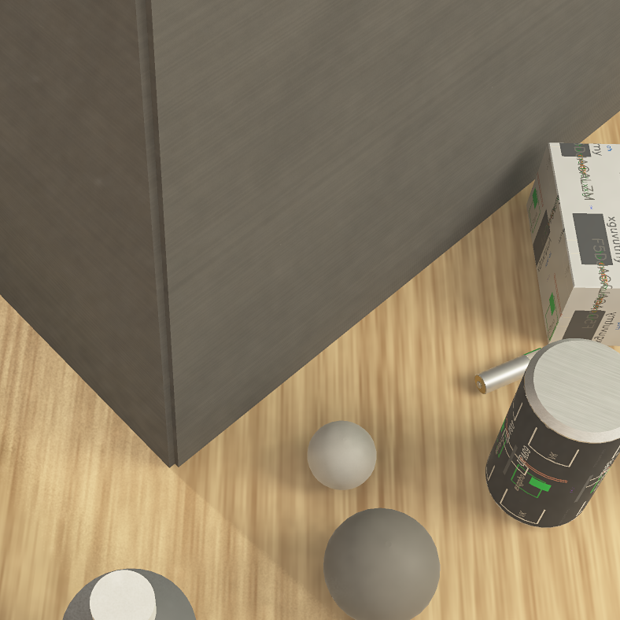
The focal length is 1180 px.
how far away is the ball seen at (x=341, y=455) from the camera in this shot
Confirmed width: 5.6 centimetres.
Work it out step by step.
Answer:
Physical size = 5.6 cm (as stated)
Edge pixels: (308, 455), (376, 455)
Size in pixels = 376 - 308 = 68 px
Distance = focal length * physical size / size in pixels = 1180 * 5.6 / 68 = 97.2 cm
